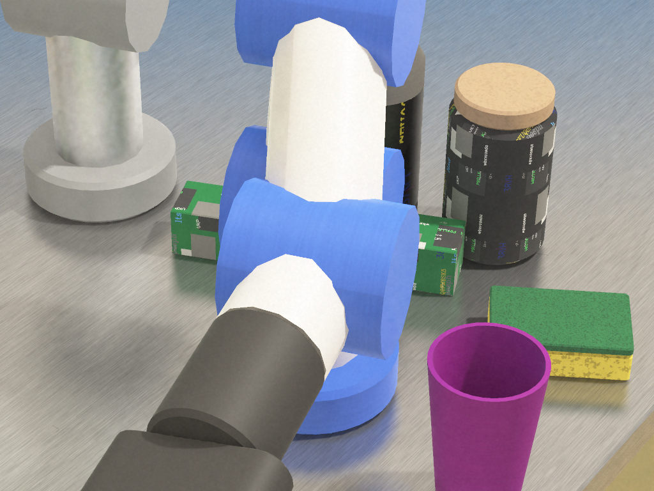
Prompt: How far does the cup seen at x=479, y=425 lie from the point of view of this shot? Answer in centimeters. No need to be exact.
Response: 99 cm.

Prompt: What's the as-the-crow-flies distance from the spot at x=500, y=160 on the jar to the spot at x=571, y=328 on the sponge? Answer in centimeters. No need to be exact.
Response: 13 cm.

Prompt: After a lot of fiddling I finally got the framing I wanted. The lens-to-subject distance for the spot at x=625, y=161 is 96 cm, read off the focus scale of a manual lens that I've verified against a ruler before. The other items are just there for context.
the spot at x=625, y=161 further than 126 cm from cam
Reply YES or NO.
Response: NO.

